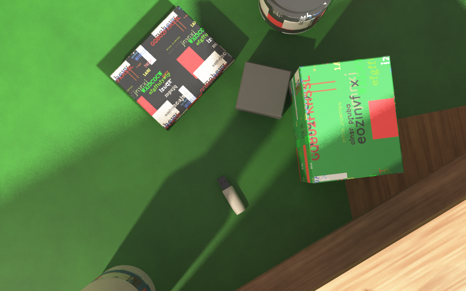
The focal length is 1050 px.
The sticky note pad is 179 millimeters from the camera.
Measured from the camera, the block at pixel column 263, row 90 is 946 millimeters away.
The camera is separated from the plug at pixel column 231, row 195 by 976 millimeters.
